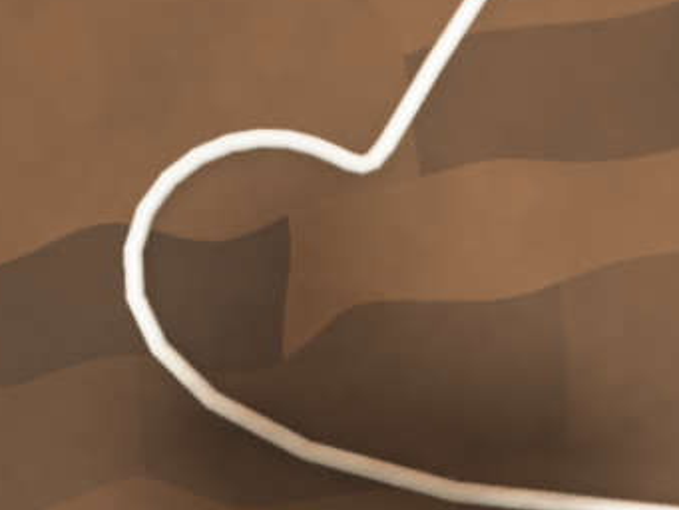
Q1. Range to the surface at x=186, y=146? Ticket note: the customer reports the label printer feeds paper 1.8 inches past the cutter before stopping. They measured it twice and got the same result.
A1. approximately 10.2 inches

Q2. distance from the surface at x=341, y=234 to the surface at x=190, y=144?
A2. approximately 2.4 inches

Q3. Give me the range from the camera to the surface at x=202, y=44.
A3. approximately 10.2 inches

